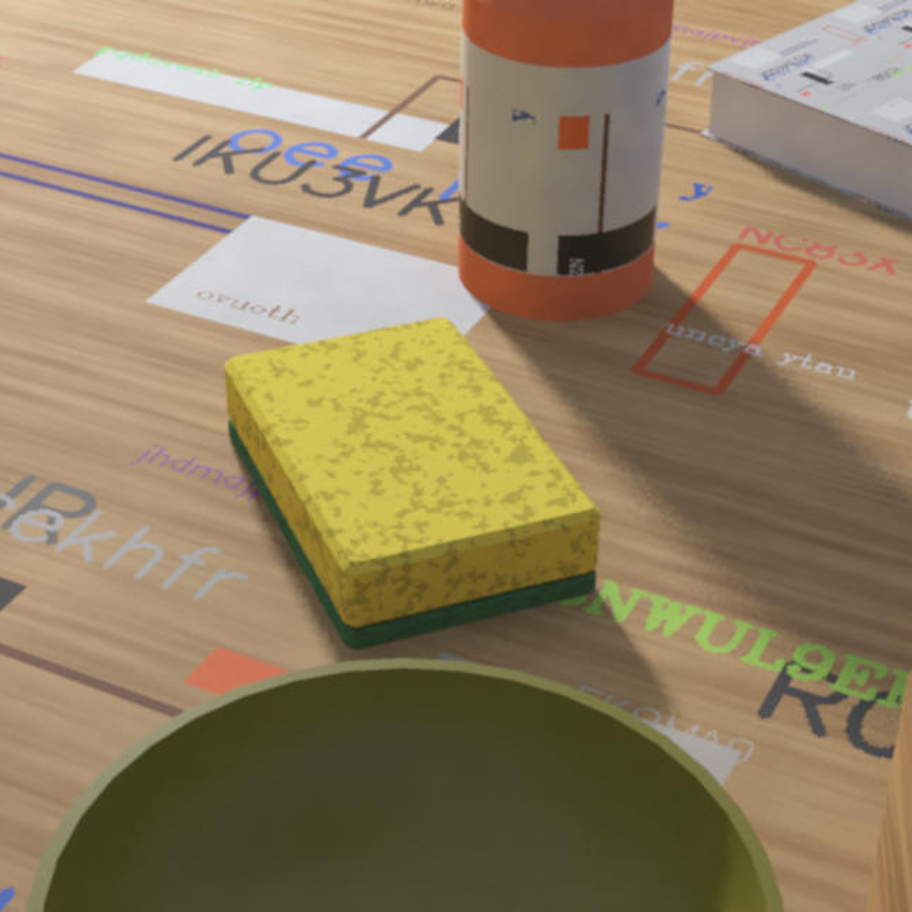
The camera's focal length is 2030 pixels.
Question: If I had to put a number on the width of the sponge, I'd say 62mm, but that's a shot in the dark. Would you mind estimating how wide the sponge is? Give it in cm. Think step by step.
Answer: Depth: about 50.3 cm
Endpoints: (270, 509), (544, 443)
Size in pixels = sqrt((544 - 270)^2 + (509 - 443)^2) = 282 px
Actual size = depth * size in pixels / focal length = 50.3 * 282 / 2030 = 7.0 cm
